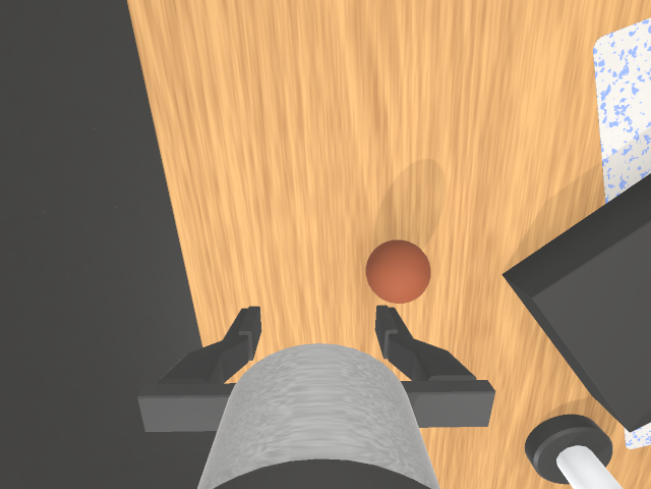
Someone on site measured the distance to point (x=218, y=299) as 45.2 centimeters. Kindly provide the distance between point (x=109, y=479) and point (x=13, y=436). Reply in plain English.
Measured in 3D, the distance from point (x=109, y=479) to point (x=13, y=436) is 73.3 centimeters.
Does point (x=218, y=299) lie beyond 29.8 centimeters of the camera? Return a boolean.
true
